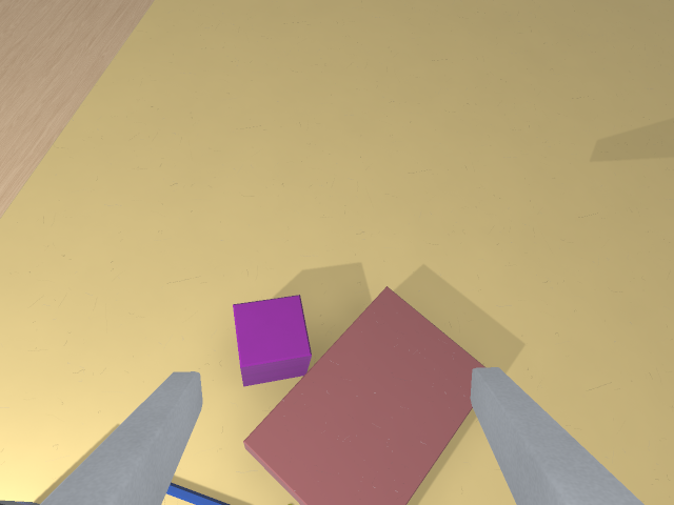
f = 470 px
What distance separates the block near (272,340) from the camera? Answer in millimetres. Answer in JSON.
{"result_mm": 341}
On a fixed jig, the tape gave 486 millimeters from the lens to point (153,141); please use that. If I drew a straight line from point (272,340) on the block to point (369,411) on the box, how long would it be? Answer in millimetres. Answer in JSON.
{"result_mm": 87}
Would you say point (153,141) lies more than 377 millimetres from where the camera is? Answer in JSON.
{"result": true}
